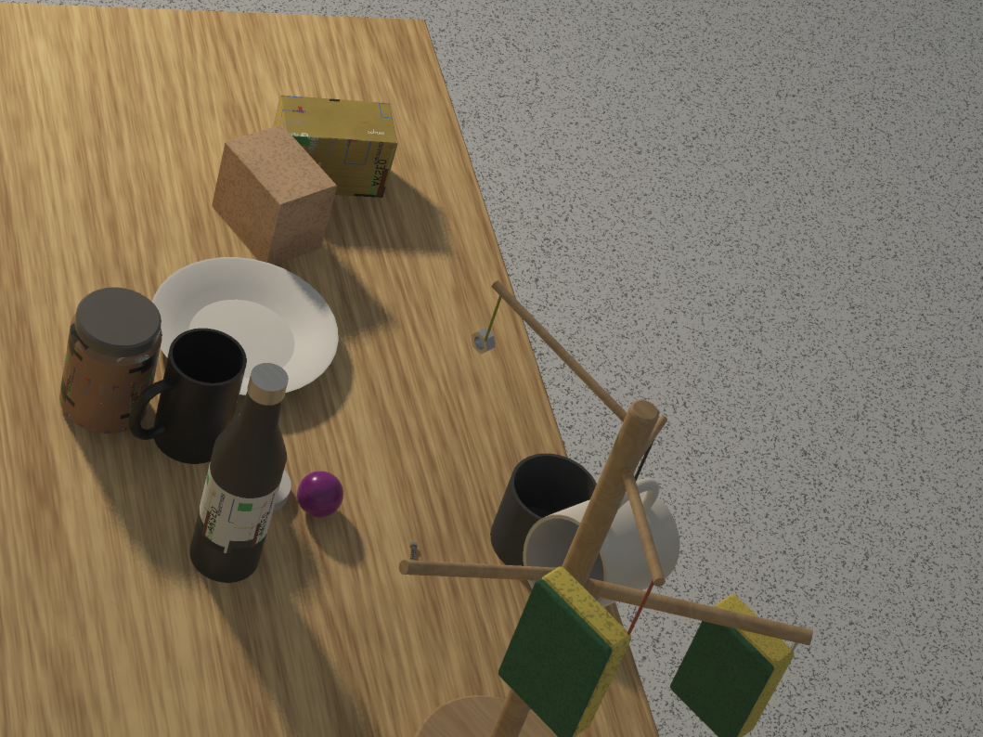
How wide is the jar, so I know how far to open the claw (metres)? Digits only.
0.08
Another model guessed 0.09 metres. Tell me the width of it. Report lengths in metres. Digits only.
0.08
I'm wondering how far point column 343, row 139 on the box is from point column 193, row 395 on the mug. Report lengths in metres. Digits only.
0.4
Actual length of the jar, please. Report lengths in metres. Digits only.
0.13
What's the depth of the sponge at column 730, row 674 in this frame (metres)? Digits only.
1.73
